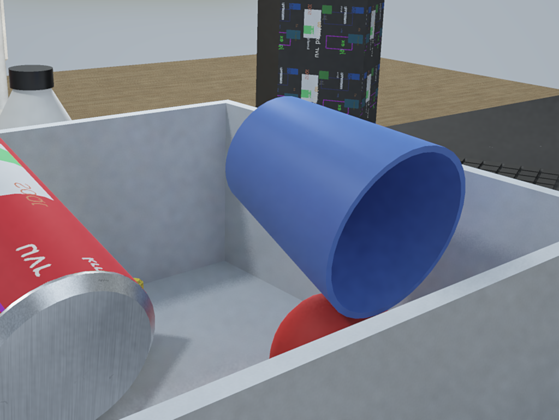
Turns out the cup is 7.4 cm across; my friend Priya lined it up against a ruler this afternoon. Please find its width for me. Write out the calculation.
Real span: about 7.4 cm (as stated)
Answer: 7.4 cm
